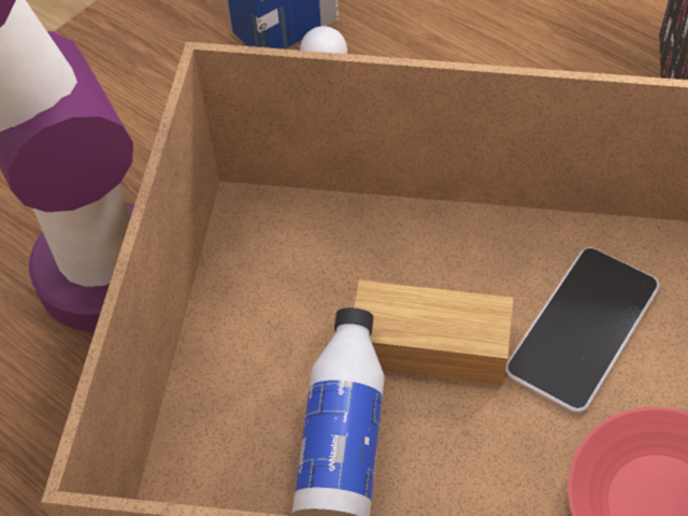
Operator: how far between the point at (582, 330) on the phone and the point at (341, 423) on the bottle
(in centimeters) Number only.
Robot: 23.7
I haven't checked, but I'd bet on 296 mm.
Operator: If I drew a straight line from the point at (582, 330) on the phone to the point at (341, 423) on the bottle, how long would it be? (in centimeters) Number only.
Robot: 23.7
